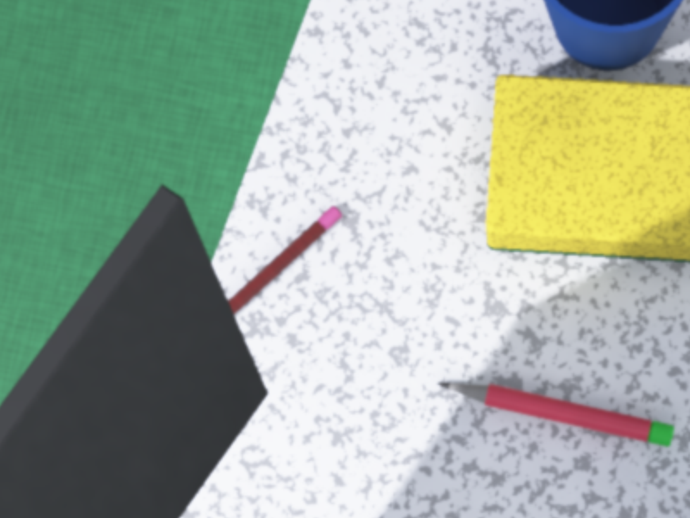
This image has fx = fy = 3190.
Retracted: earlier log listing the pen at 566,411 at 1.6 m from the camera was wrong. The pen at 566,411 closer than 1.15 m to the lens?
no
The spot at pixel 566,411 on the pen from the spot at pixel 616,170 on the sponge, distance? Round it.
0.11 m
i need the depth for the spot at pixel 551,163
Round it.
1.41 m
